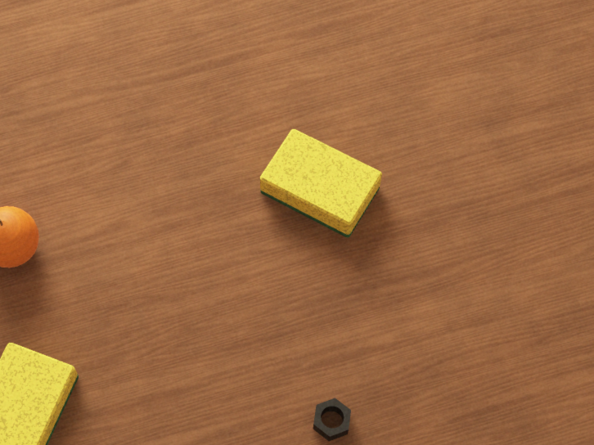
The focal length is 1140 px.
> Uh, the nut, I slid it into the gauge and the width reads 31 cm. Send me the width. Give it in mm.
That 31 cm doesn't fit this picture. I'd estimate 31 mm.
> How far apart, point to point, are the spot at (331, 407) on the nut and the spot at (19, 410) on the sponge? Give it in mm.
About 287 mm
